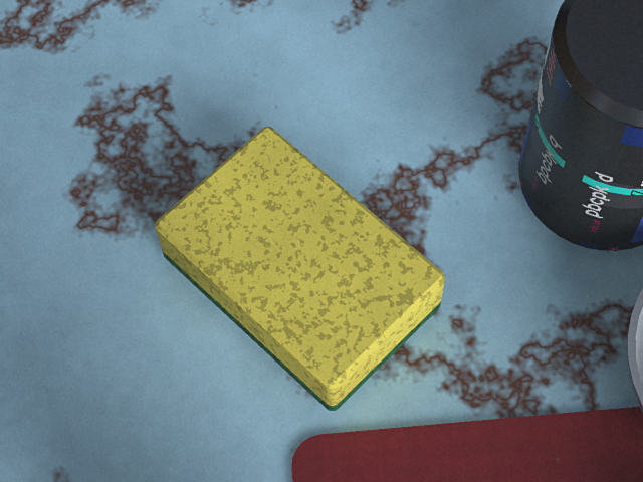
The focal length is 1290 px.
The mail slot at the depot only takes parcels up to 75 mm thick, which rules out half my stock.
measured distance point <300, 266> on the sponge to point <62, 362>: 108 mm
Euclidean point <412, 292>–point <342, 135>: 100 mm
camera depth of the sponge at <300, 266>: 519 mm
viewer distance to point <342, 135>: 581 mm
